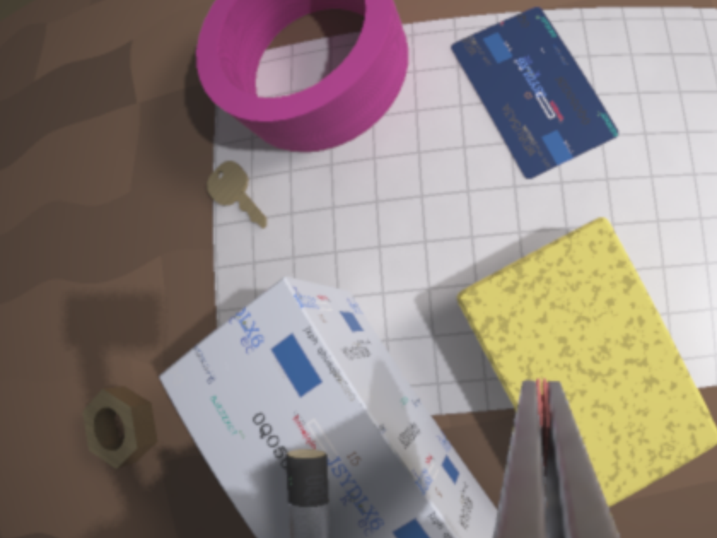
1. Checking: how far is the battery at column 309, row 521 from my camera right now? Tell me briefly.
The battery at column 309, row 521 sits 17.4 cm from the camera.
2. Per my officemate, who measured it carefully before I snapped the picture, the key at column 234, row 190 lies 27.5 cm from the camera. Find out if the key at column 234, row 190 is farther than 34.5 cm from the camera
No.
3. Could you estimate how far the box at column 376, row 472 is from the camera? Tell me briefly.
The camera sees the box at column 376, row 472 at a depth of 16.9 cm.
